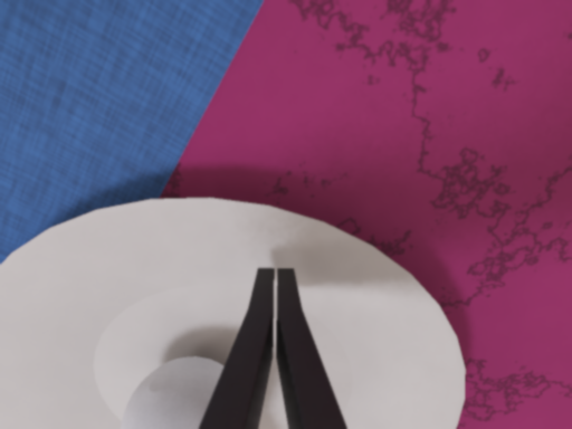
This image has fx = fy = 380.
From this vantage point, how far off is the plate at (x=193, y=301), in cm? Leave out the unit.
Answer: 17
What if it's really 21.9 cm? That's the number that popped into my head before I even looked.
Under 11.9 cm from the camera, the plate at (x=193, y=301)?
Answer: No
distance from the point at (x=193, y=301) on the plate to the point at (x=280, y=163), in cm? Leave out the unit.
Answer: 7.6
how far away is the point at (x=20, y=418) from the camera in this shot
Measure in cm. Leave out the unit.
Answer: 19.1
